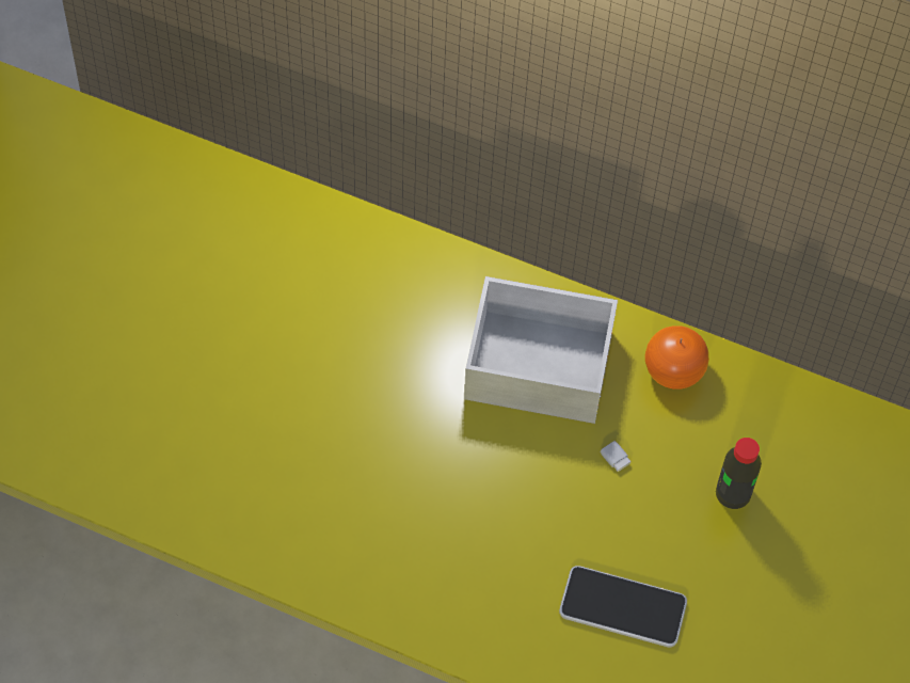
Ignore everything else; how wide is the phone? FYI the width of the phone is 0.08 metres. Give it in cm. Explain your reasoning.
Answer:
True span ≈ 8.0 cm (your figure)
So the width is 8.0 cm.
